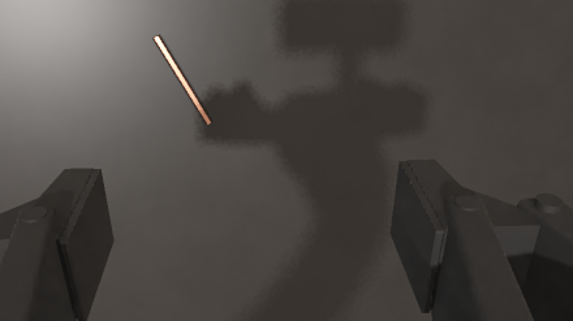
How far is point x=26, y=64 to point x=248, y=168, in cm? ~17.4 cm
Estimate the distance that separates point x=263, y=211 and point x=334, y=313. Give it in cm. ~11.9 cm
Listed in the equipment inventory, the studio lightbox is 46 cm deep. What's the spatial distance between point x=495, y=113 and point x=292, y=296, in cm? ~22.7 cm
